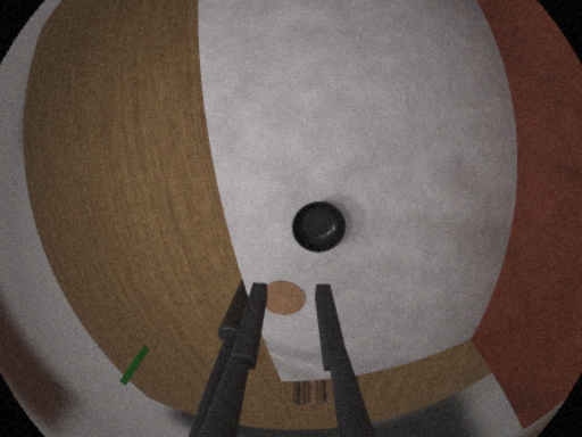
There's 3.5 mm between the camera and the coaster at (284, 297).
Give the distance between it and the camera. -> About 444 mm, going by the photo. Is 3.5 mm a typo?
